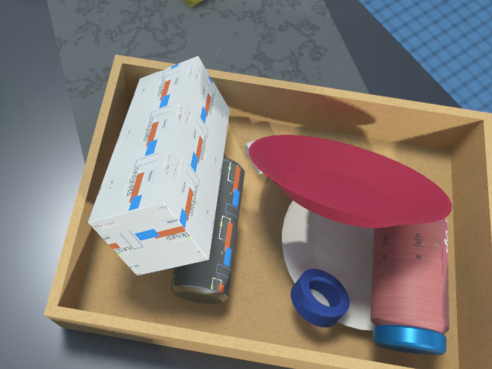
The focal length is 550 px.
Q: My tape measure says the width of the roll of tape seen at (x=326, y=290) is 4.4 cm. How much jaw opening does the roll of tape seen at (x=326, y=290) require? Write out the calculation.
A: True span = 4.4 cm (from the question)
No estimate is needed, so the answer is 4.4 cm.
